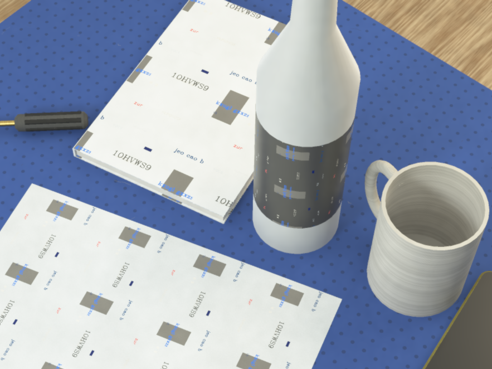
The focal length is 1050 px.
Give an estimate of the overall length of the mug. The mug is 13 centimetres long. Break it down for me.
Physical span = 13.0 cm, as given
There's nothing to calculate: the length is 13.0 cm.
